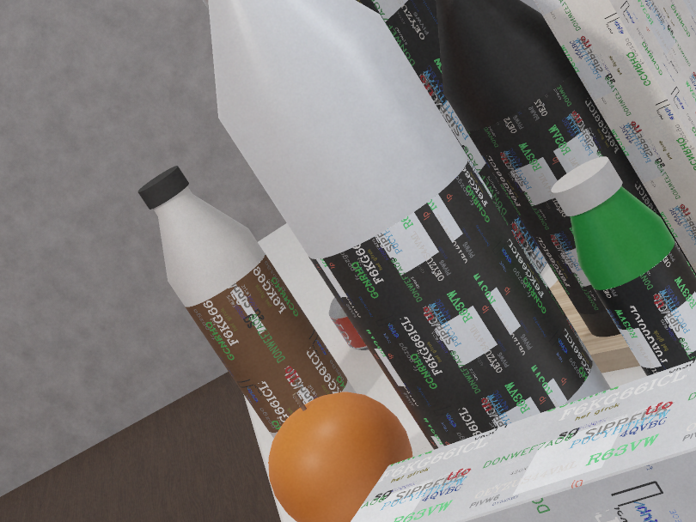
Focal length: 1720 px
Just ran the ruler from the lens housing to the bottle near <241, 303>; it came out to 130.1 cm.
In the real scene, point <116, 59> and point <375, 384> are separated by 410.9 cm, point to point.
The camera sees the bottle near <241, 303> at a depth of 130.1 cm.
